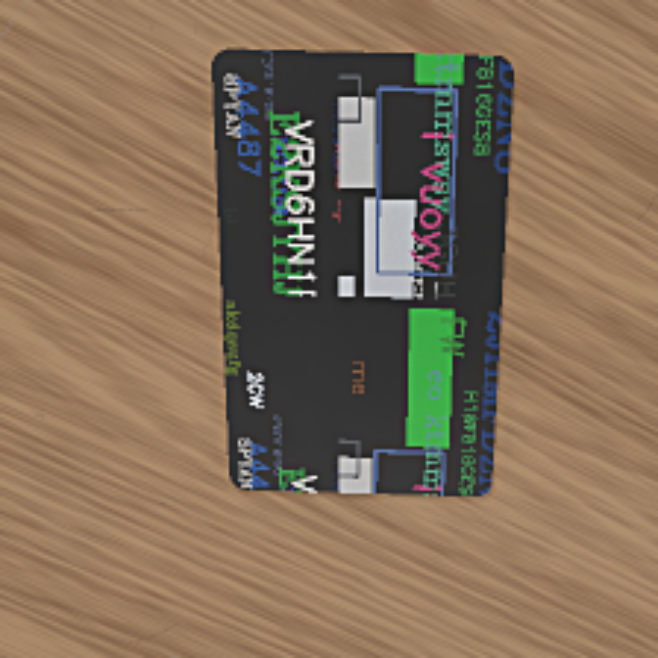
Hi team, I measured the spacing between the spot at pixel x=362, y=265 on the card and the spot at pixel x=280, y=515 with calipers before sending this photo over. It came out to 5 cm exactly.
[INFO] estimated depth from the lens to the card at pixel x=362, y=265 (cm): 14.5
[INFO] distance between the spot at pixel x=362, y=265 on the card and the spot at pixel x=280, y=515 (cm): 5
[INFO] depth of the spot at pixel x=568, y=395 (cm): 14.7
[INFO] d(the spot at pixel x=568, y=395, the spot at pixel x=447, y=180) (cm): 4.3
